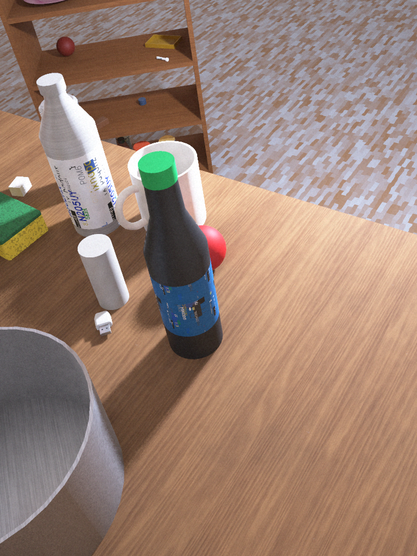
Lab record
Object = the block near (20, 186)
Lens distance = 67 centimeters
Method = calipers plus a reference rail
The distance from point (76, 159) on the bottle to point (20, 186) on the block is 16.9 centimeters.
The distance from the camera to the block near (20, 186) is 67 centimeters.
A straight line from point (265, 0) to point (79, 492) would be 288.7 centimeters long.
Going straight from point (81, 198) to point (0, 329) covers 20.5 centimeters.
